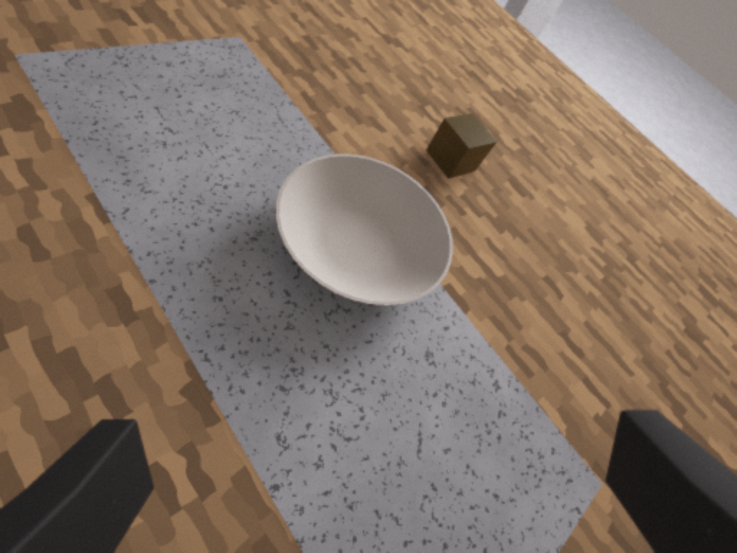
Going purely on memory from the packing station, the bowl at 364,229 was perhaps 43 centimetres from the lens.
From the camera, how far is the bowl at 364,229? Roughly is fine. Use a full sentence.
The scene depth at the bowl at 364,229 is 41 centimetres.
